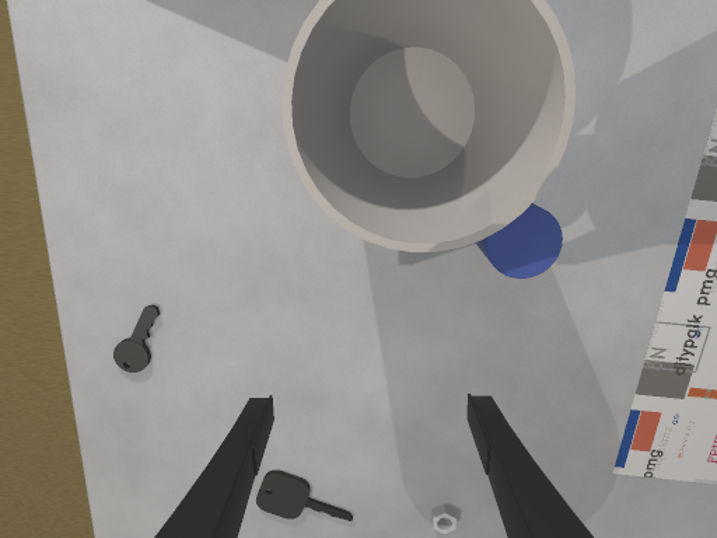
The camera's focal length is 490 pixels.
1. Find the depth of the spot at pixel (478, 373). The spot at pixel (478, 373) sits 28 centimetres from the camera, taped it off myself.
28 centimetres.
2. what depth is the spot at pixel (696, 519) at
About 30.2 centimetres.
